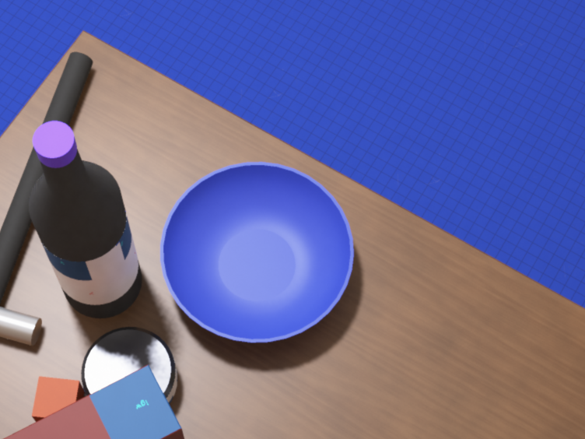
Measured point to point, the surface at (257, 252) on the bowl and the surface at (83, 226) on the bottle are 24.8 centimeters apart.
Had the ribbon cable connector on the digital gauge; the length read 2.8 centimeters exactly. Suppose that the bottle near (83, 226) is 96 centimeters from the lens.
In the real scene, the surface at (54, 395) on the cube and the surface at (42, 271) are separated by 13.6 centimeters, point to point.
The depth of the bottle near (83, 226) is 96 centimeters.
